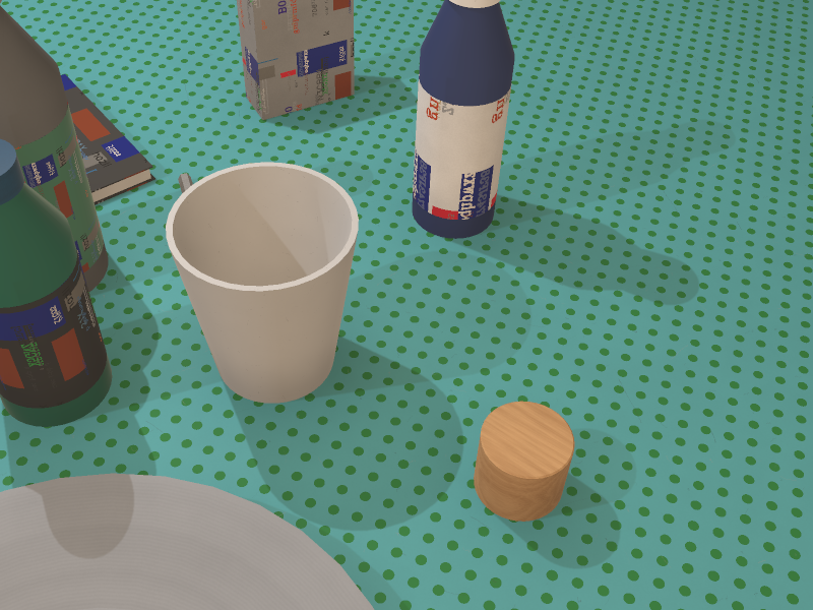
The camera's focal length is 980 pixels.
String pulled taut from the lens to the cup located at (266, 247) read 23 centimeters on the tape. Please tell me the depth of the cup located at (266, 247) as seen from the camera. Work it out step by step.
Distance ≈ 23.0 cm, as given
Answer: 23.0 cm
